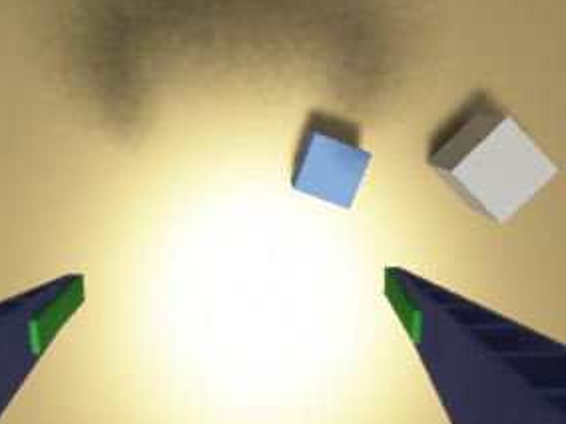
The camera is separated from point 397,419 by 28 cm.
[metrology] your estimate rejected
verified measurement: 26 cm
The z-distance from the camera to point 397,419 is 26 cm.
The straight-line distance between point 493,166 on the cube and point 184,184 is 13 cm.
